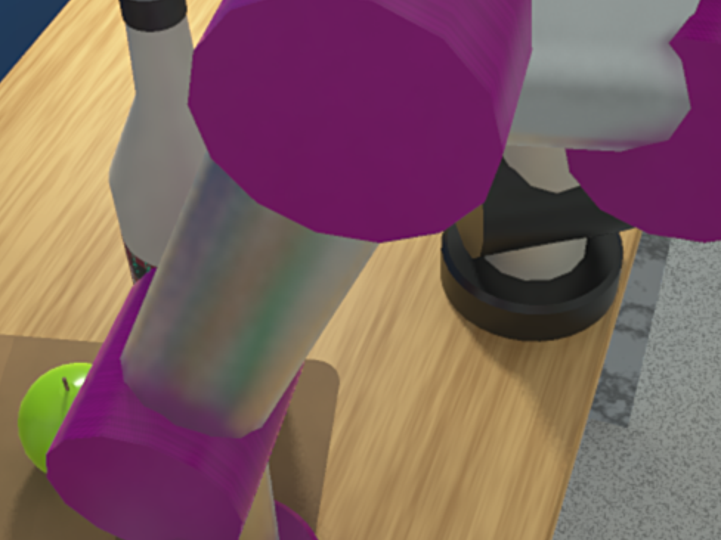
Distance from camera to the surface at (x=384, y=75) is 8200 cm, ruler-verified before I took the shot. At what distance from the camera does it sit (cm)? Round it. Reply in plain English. About 31 cm, going by the photo. Is 8200 cm a typo?
